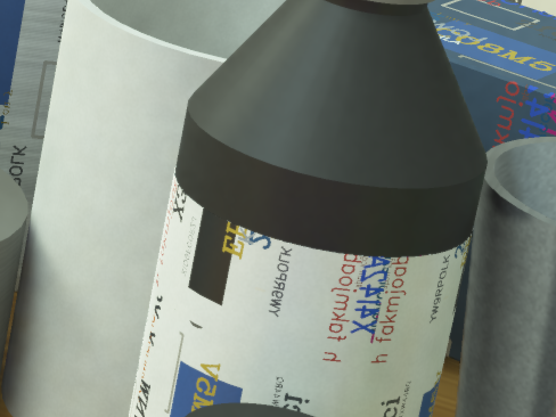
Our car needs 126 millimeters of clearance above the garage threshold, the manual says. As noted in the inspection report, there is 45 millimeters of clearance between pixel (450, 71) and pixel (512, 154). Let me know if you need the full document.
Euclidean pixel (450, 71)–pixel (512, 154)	45 millimeters.
